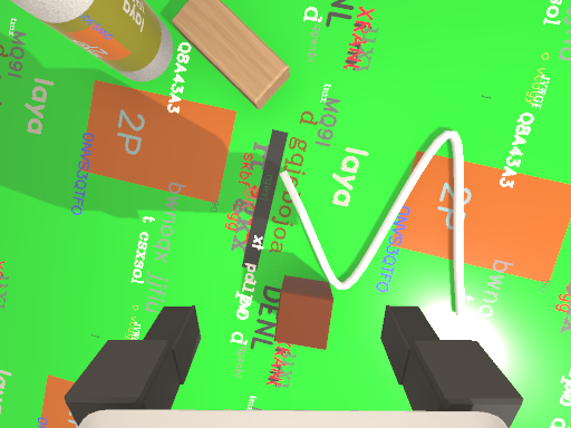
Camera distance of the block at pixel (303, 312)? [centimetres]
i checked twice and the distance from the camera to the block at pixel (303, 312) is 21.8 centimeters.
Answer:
The camera is 21.8 centimeters from the block at pixel (303, 312).
